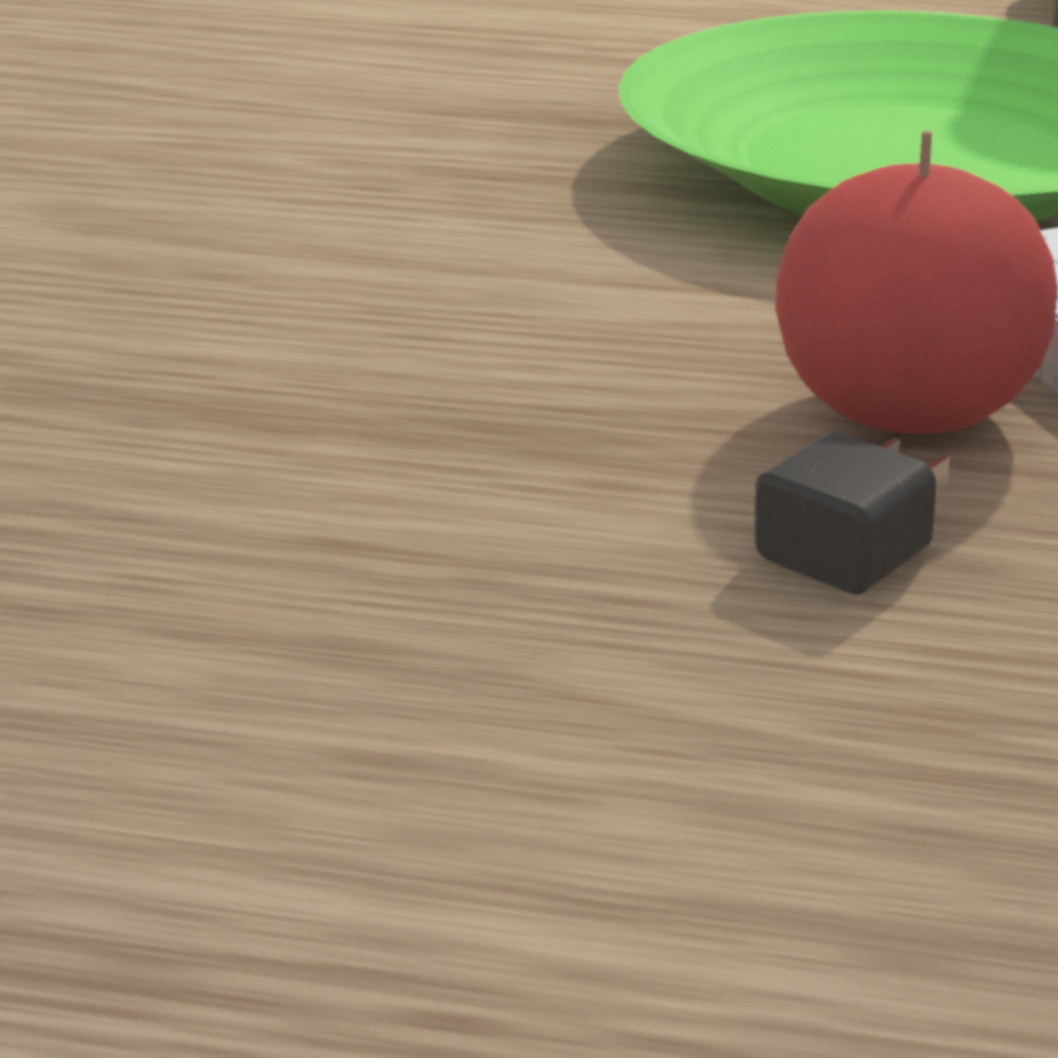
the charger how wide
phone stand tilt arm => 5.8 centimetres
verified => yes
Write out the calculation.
Depth ≈ 41.1 cm
Opposite edges: (758, 477), (931, 535)
Apparent span = √((931 - 758)² + (535 - 477)²) = 182 px
Focal length ≈ 2010 px
Real span = depth × apparent span / focal length = 41.1 × 182 / 2010 = 3.7 cm
